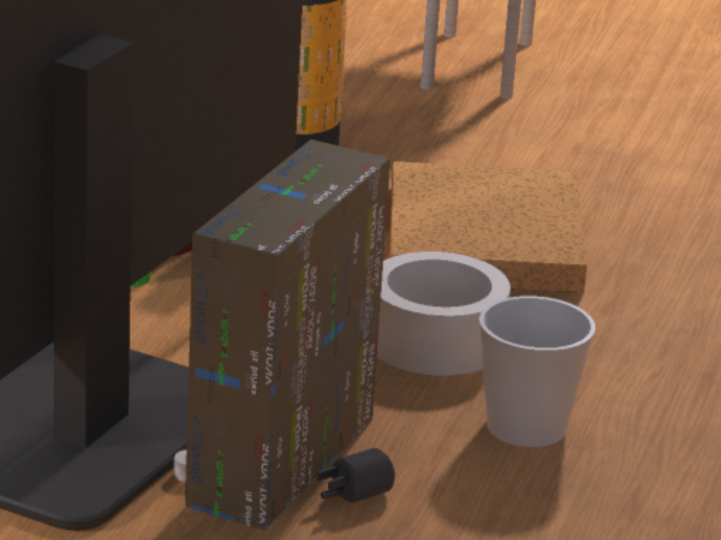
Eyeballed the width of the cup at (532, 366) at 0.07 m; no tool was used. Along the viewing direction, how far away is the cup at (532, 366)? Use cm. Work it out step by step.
True span ~ 6.6 cm
Edge pixels: (484, 371), (583, 371)
Span in the image = 583 - 484 = 99 px
Focal length ~ 2690 px
Distance = focal length * true span / span in the image = 2690 * 6.6 / 99 = 179.3 cm
